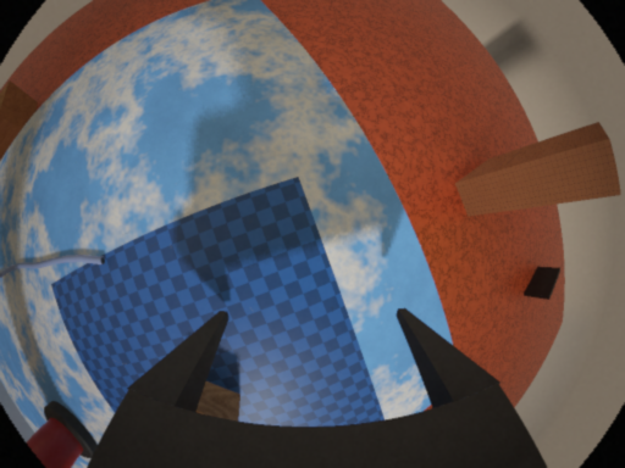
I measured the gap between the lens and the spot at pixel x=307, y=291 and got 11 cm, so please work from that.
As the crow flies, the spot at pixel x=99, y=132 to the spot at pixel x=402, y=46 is 166 cm.
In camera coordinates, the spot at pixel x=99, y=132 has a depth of 8.3 cm.
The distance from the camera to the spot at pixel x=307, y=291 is 11 cm.
